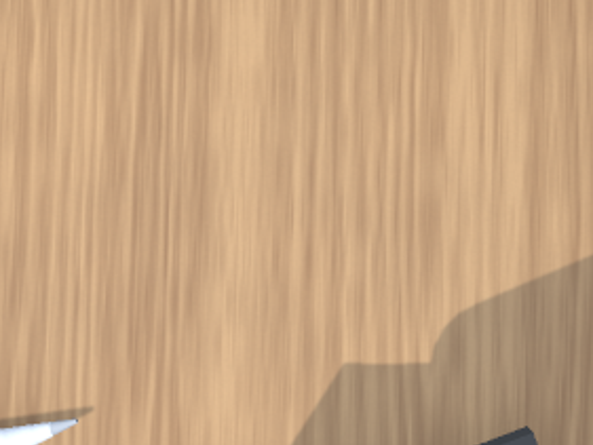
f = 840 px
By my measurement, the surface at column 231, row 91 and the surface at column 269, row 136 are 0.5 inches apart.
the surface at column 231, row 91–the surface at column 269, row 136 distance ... 0.5 inches
